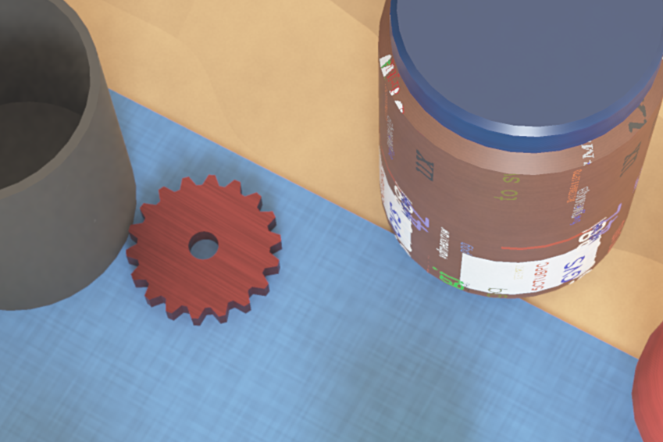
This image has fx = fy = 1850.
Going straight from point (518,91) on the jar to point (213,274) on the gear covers 15.3 cm.
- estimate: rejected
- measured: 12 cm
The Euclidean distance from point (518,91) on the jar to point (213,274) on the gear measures 12 cm.
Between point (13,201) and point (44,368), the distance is 6.9 cm.
